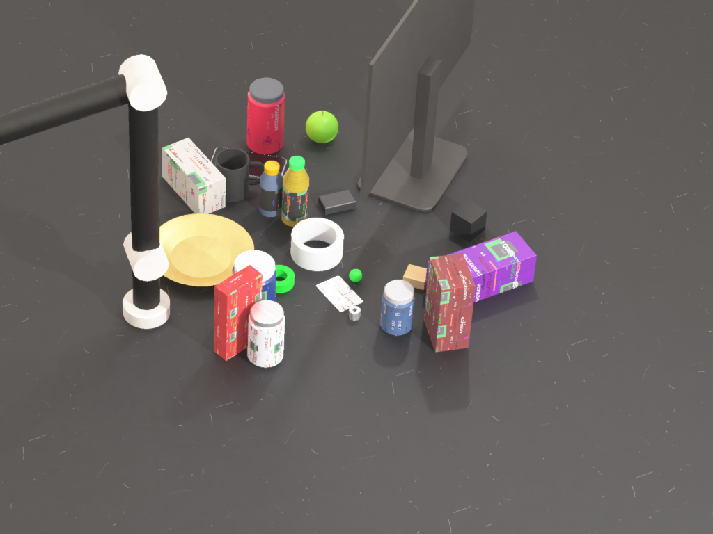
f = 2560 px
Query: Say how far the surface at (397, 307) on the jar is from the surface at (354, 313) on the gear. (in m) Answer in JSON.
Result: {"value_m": 0.11}
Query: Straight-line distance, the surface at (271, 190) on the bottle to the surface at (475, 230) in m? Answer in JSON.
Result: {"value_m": 0.41}
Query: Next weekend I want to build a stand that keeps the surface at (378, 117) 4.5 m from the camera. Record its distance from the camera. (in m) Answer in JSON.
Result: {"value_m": 4.86}
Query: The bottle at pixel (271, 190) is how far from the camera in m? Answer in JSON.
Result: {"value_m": 5.06}
